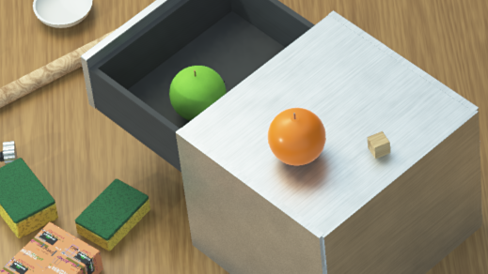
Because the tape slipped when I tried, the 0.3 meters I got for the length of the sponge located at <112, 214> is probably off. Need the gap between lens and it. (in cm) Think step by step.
Actual size ≈ 9.5 cm
Opposite edges: (88, 238), (137, 189)
Size in pixels = √((137 - 88)² + (238 - 189)²) = 69 px
Focal length ≈ 2780 px
Distance from the camera = focal length · actual size / size in pixels = 2780 · 9.5 / 69 = 382.8 cm
